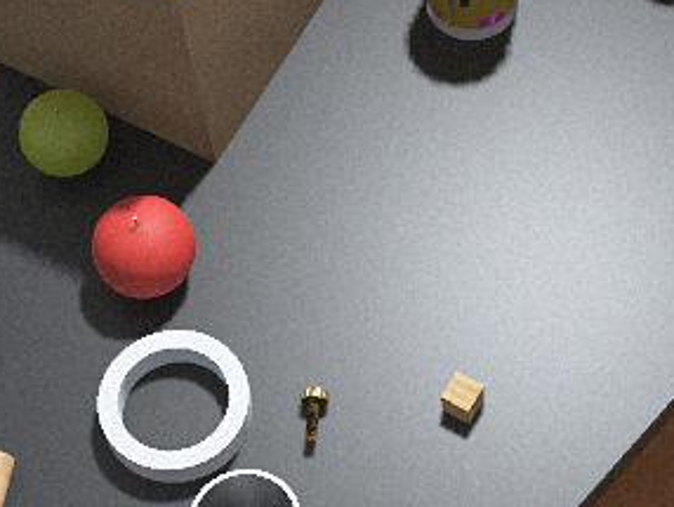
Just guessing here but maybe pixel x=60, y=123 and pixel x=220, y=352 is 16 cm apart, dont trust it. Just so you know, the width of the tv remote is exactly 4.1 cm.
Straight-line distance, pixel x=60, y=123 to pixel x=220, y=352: 20 cm.
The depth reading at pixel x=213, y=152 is 171 cm.
